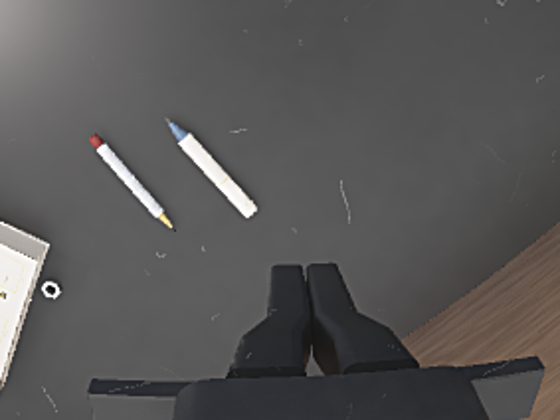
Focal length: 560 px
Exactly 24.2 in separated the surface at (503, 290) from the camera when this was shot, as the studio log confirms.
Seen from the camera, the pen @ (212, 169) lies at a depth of 12.4 in.
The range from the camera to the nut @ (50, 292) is 13.5 in.
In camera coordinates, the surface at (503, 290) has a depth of 24.2 in.
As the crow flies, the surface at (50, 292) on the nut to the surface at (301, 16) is 9.2 in.
